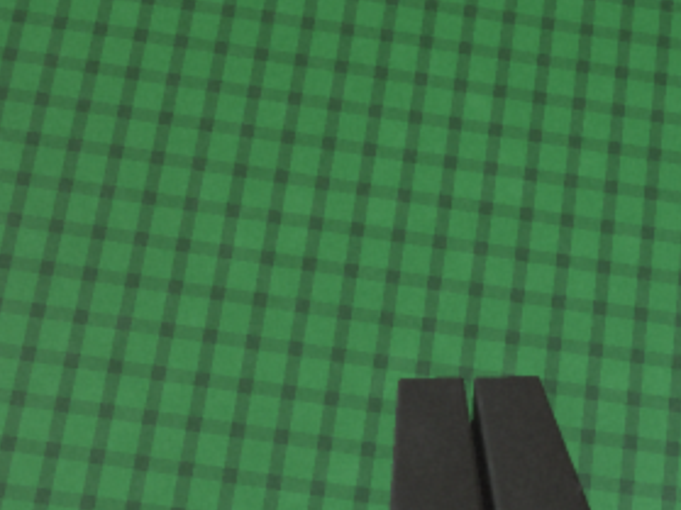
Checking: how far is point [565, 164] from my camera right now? Approximately 23.8 centimeters.
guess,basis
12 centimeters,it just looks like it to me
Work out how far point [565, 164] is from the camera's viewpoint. I'd say 23.8 centimeters.
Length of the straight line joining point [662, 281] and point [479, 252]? ~4.9 centimeters
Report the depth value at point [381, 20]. Its depth is about 24.3 centimeters.
